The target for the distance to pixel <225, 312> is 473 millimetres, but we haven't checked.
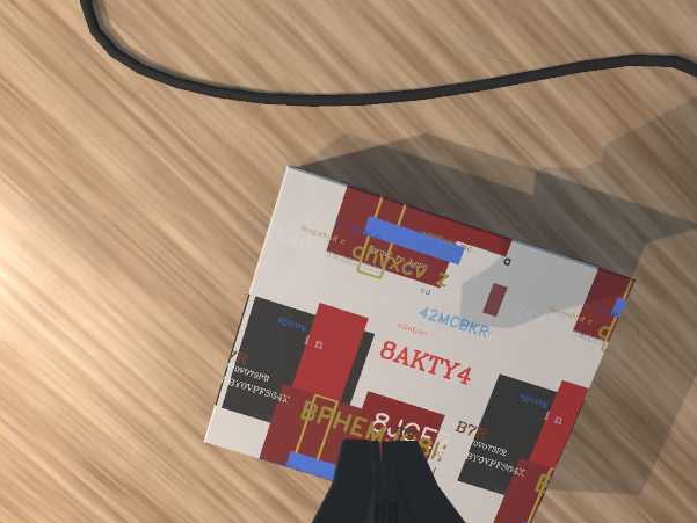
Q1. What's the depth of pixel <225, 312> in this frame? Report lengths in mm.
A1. 240 millimetres

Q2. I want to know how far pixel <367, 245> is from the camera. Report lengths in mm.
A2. 196 millimetres

